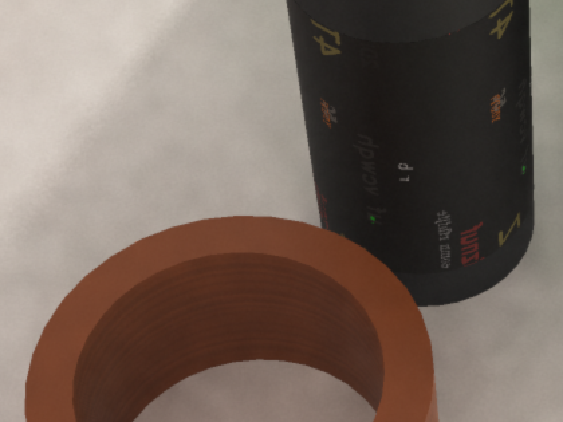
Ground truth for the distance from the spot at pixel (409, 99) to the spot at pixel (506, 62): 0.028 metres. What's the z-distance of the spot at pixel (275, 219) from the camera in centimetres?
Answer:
57.7
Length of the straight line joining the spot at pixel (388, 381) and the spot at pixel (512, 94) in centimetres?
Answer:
8.6
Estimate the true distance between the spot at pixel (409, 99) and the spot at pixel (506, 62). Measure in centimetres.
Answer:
2.8
